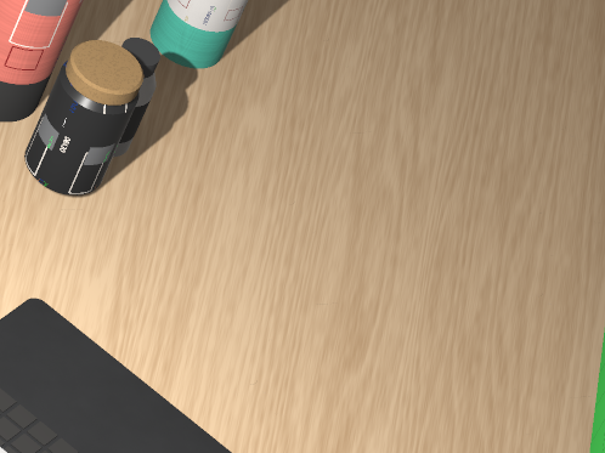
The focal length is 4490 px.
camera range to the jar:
10.7 ft
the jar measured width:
0.2 ft
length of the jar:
0.4 ft
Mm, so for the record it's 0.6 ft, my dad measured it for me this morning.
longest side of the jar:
0.6 ft
